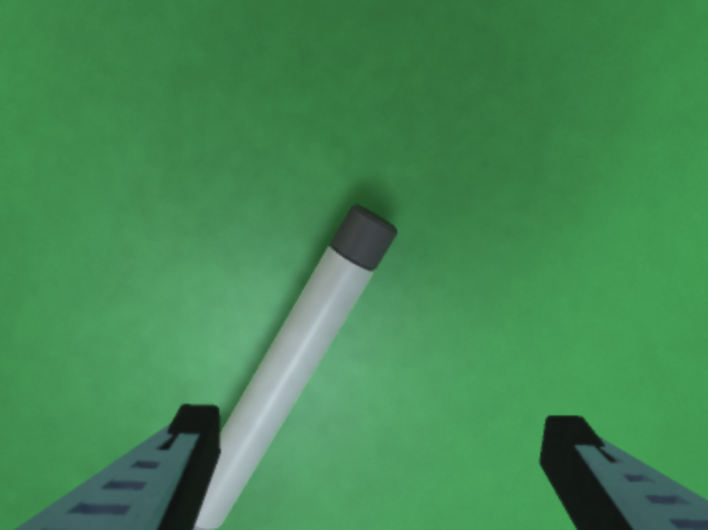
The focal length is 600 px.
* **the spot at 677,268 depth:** 181 mm.
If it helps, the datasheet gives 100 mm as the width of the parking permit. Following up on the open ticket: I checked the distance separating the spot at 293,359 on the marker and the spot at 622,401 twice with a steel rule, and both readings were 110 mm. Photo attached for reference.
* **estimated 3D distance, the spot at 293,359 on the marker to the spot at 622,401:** 110 mm.
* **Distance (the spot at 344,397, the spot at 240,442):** 36 mm.
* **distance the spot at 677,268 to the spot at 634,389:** 42 mm.
